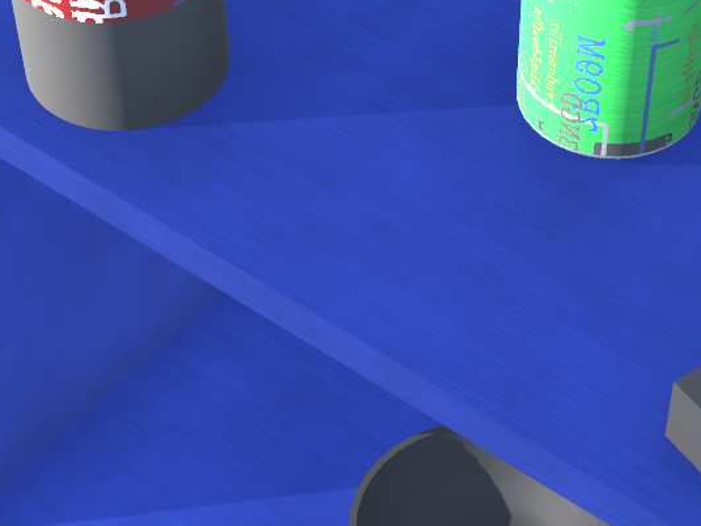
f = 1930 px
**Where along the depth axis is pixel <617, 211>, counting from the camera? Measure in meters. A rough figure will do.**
0.53

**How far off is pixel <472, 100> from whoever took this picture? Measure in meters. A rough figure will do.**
0.56

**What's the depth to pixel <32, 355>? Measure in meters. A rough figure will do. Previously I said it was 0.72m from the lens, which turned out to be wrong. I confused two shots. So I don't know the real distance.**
0.79

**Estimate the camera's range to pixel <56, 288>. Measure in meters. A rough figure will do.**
0.78

